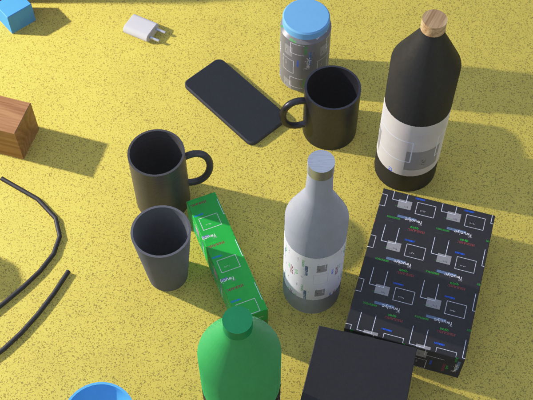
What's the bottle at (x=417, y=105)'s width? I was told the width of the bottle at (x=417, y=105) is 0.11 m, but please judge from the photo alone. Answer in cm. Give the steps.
Depth ≈ 130.9 cm
Edges: (385, 92), (451, 108)
Size in pixels = √((451 − 385)² + (108 − 92)²) = 68 px
Focal length ≈ 1020 px
Real size = depth × size in pixels ÷ focal length = 130.9 × 68 ÷ 1020 = 8.7 cm
